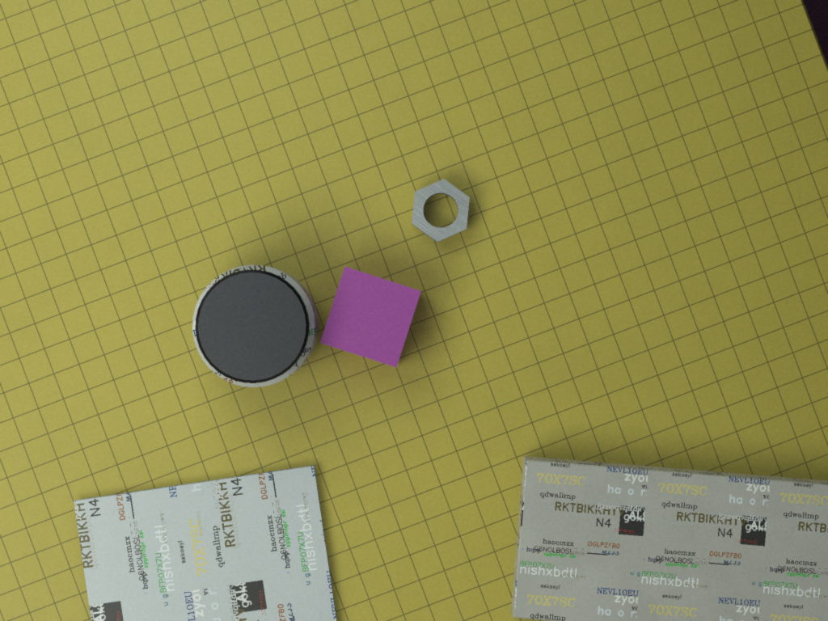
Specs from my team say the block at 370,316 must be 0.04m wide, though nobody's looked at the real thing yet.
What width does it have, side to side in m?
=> 0.05m
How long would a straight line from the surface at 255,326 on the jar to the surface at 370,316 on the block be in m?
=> 0.09m
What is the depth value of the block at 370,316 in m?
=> 1.97m
